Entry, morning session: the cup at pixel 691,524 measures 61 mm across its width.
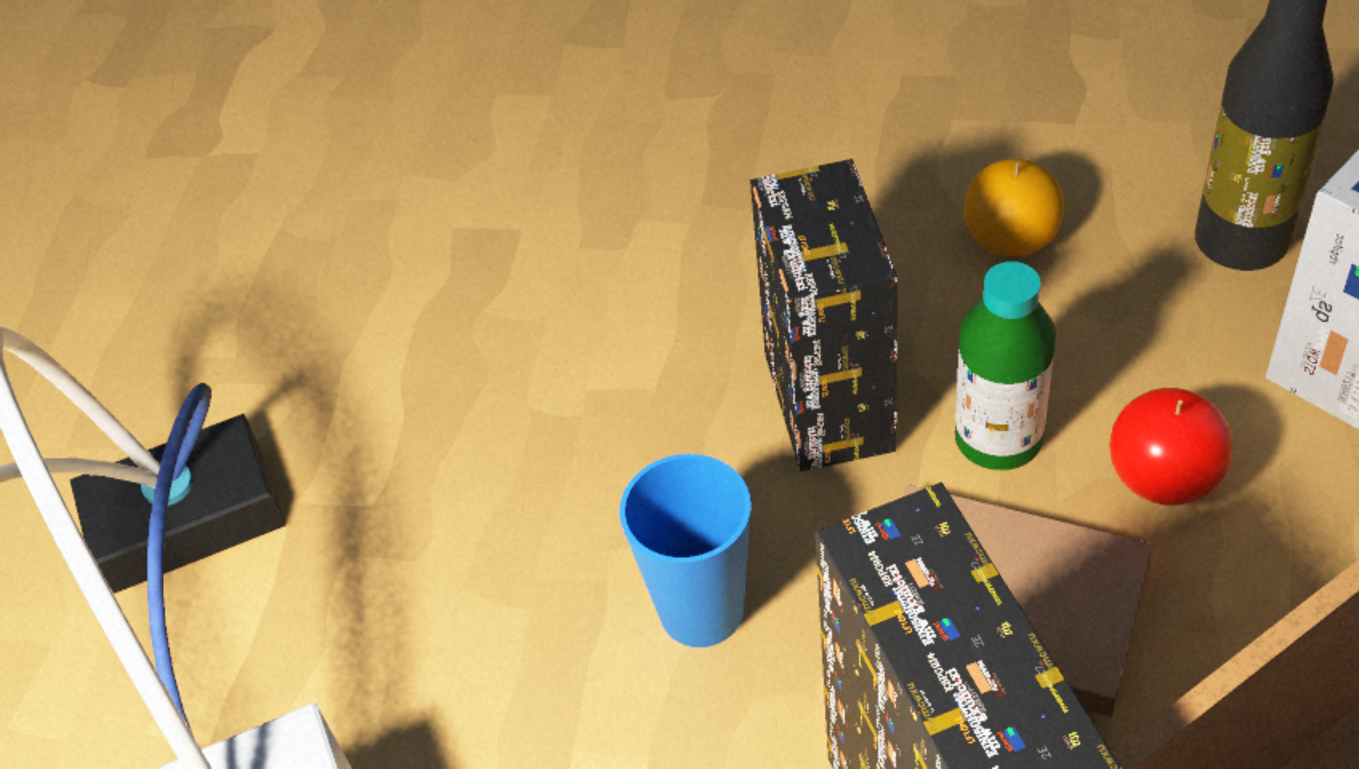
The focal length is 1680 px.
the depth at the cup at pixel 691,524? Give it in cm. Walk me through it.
True size = 6.1 cm (from the question)
Edge pixels: (632, 550), (747, 550)
Size in pixels = 747 - 632 = 115 px
Depth = focal length × true size / size in pixels = 1680 × 6.1 / 115 = 89.1 cm
